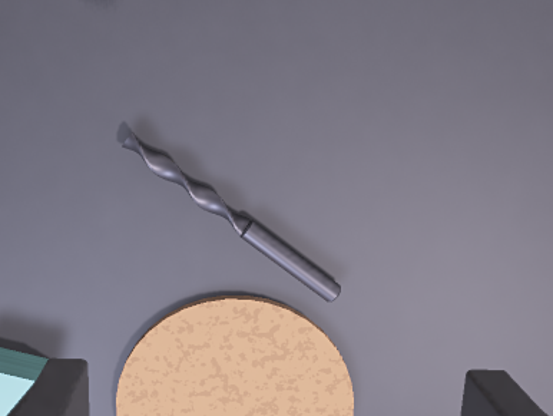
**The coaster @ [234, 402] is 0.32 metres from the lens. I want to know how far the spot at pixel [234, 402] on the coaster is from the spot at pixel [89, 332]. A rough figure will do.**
roughly 0.08 metres

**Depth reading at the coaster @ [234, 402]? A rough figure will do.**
0.32 metres

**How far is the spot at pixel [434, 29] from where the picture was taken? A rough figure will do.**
roughly 0.29 metres

